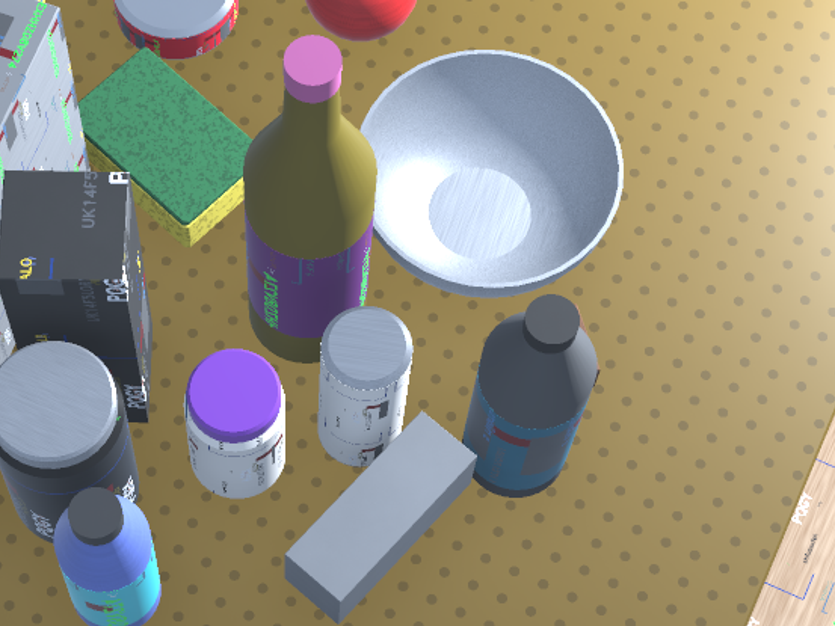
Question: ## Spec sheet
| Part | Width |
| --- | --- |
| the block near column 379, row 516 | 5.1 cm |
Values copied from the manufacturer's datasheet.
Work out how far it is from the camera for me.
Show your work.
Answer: True size = 5.1 cm (given)
Edge pixels: (349, 487), (410, 545)
Size in pixels = sqrt((410 - 349)^2 + (545 - 487)^2) = 84 px
Focal length: about 2000 px
Depth = focal length * true size / size in pixels = 2000 * 5.1 / 84 = 121.4 cm
